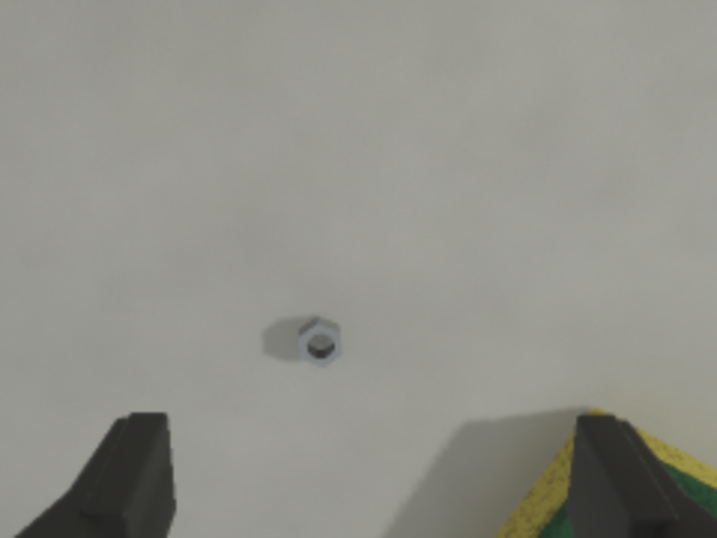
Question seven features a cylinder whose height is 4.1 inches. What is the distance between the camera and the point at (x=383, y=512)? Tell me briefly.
Around 10.9 inches.
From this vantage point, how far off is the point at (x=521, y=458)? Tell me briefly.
10.7 inches, roughly.
